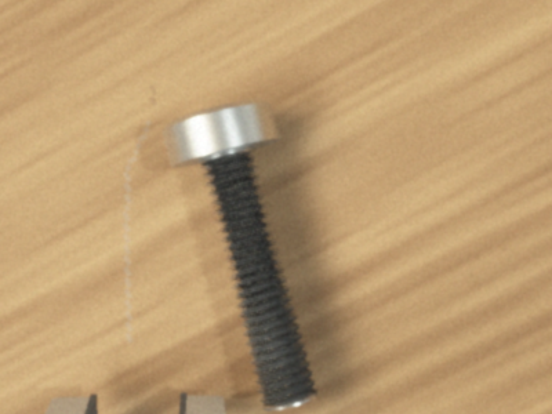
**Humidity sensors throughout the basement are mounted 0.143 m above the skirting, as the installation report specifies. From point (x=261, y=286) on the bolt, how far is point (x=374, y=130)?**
approximately 0.028 m

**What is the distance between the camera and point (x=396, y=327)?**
approximately 0.134 m

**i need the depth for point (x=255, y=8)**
approximately 0.136 m

